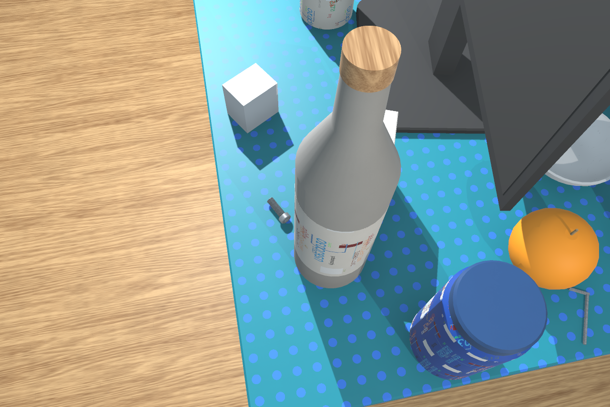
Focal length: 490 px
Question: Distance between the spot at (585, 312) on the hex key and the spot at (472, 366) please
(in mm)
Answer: 186

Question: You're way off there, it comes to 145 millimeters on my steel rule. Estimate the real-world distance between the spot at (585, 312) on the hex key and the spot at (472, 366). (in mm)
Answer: 145

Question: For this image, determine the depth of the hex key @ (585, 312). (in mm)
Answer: 387

